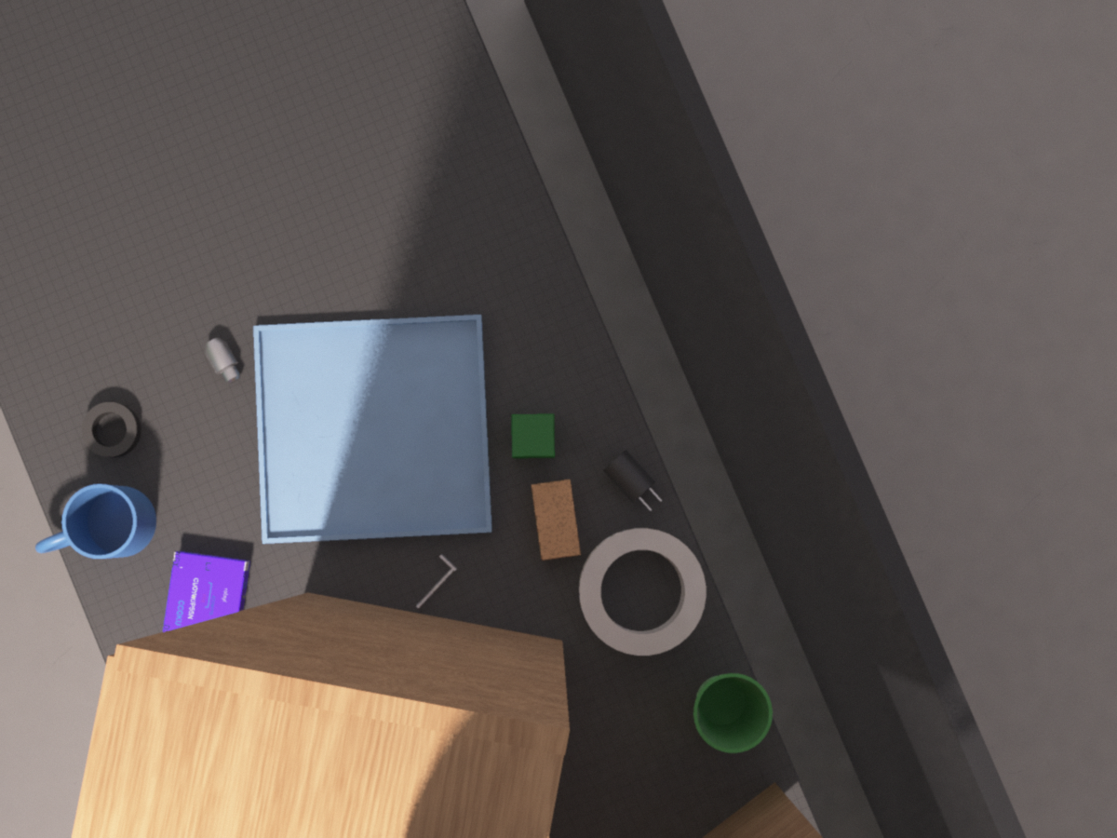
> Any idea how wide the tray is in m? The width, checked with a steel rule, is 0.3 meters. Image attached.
0.3
